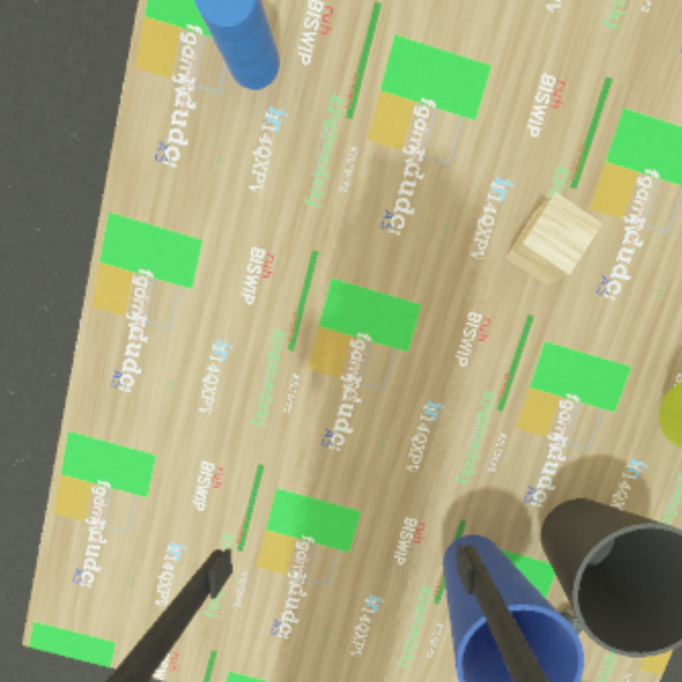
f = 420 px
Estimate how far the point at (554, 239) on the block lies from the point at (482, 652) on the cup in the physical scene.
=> Roughly 26.6 centimetres.
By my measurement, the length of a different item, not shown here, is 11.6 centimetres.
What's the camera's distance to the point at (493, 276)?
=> Roughly 30.6 centimetres.
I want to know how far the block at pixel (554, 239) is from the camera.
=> Roughly 26.9 centimetres.
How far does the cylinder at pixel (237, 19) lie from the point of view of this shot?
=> Roughly 27.7 centimetres.
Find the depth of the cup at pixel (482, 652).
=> Roughly 22 centimetres.
